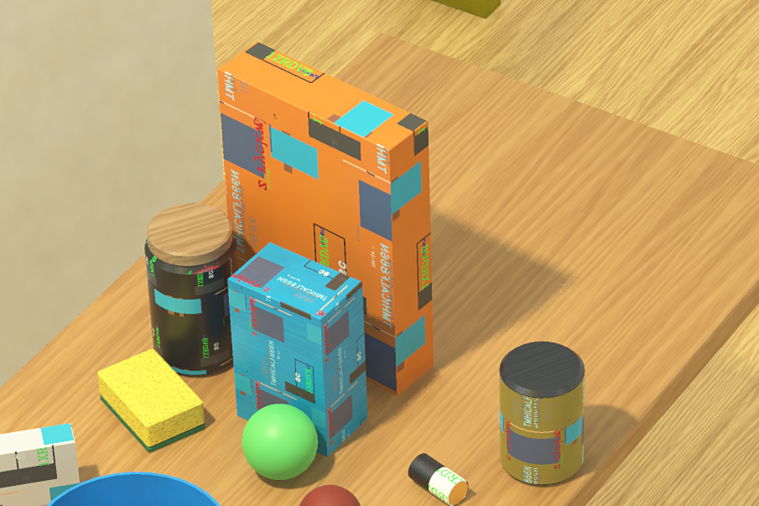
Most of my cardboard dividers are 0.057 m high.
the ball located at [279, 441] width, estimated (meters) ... 0.07
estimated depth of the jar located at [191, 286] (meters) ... 3.2
